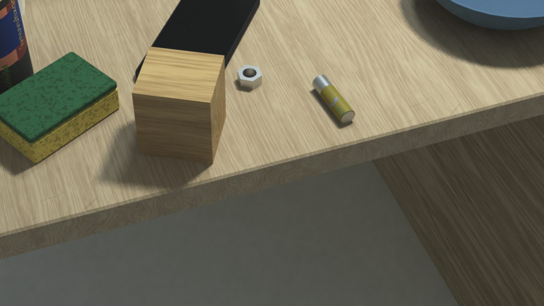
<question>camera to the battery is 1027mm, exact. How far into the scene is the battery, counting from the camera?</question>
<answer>1027mm</answer>
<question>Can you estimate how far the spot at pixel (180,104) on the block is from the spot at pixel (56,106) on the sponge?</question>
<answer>145mm</answer>
